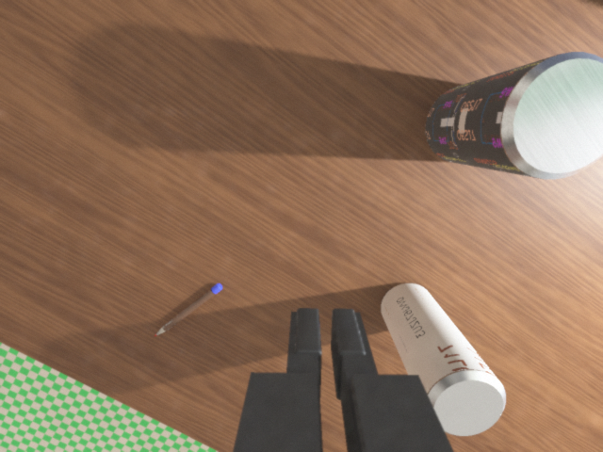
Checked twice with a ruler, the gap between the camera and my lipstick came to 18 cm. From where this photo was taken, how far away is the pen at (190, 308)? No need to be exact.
33 cm
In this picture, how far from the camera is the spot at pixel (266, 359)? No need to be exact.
36 cm
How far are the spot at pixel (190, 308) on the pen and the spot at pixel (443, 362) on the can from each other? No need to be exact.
24 cm
